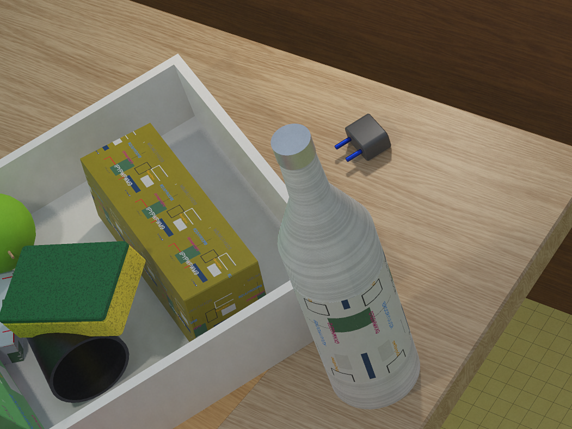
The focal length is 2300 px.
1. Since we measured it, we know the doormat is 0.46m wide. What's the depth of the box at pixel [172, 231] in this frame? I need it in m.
1.94
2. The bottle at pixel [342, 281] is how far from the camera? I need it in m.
1.75
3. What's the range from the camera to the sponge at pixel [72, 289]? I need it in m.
1.9
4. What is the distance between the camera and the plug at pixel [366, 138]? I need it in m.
2.04
